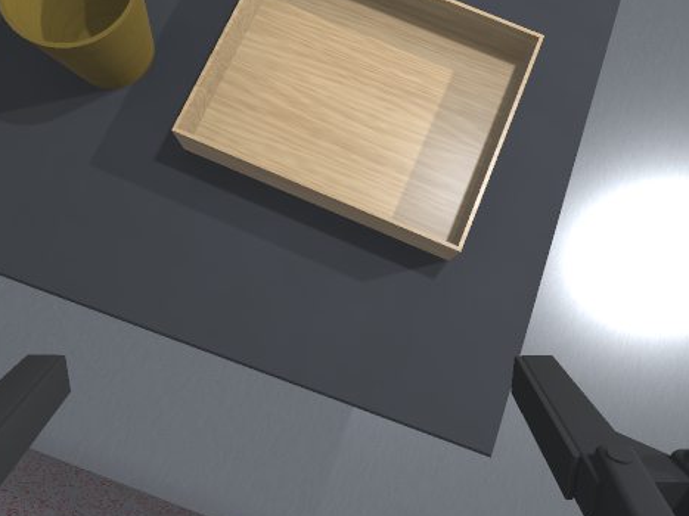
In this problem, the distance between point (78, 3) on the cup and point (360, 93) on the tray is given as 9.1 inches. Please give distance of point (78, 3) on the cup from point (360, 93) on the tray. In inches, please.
9.1 inches

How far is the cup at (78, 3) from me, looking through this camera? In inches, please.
roughly 17.4 inches

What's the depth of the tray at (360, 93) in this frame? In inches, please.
roughly 18.3 inches

